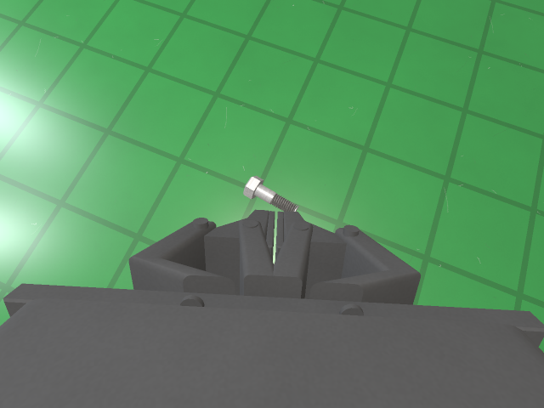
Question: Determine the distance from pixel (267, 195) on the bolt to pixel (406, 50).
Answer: 154 millimetres

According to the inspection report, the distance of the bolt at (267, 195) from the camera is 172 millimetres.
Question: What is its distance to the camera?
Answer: 172 millimetres

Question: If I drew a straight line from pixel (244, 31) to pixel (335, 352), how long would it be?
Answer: 231 millimetres

